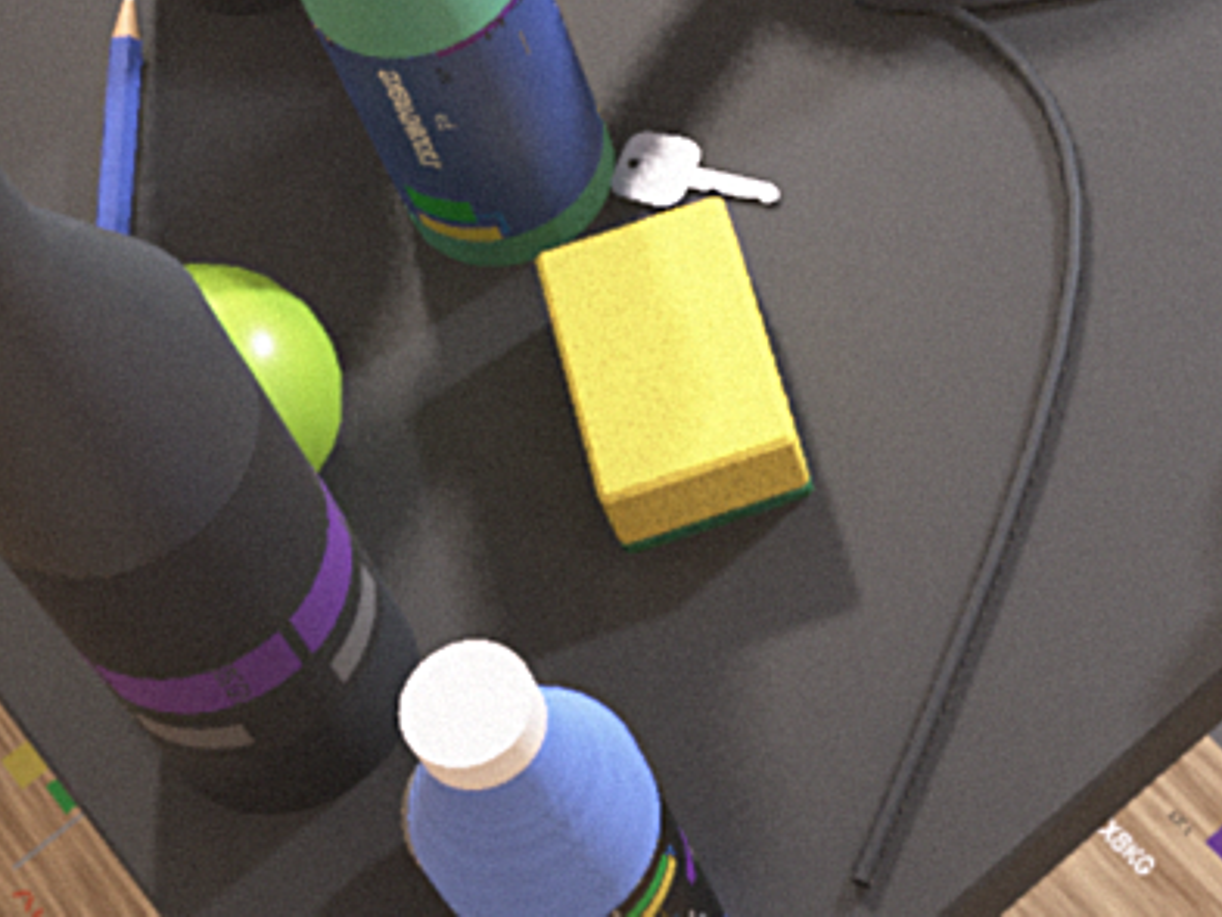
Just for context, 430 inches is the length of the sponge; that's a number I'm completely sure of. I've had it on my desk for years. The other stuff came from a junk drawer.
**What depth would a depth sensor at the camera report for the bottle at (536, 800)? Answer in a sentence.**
It's about 29.4 inches away.

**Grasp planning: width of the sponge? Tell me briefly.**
roughly 2.2 inches

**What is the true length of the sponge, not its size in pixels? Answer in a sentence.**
I think there's been a mix-up: it looks like 3.6 inches, not 430 inches.

